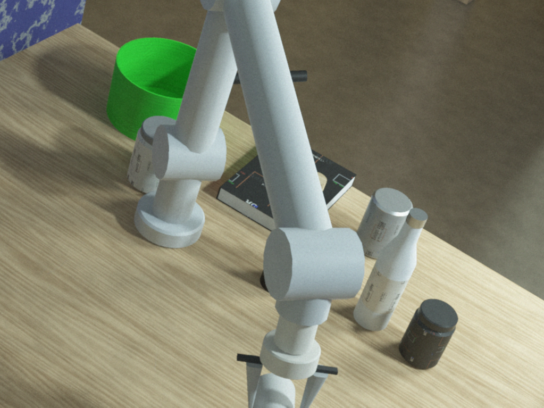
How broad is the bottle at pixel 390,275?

~0.06 meters

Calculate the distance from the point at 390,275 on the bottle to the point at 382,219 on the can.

~0.19 meters

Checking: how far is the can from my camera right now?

~2.01 meters

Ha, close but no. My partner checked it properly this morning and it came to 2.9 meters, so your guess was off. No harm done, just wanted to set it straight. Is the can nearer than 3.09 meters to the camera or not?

yes

